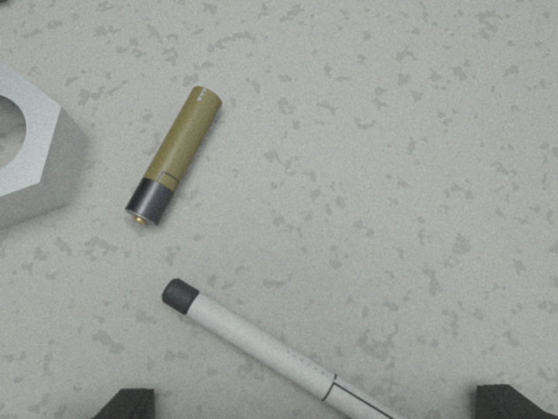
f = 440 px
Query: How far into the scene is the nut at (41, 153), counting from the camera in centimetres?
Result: 11.7
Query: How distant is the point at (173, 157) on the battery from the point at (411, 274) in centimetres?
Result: 7.8
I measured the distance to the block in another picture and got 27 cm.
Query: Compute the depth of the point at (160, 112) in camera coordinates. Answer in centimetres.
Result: 14.4
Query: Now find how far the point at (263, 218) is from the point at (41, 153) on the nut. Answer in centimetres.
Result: 6.3
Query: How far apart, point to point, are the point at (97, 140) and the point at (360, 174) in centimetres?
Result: 8.4
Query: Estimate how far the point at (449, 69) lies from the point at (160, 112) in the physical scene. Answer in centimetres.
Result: 9.9
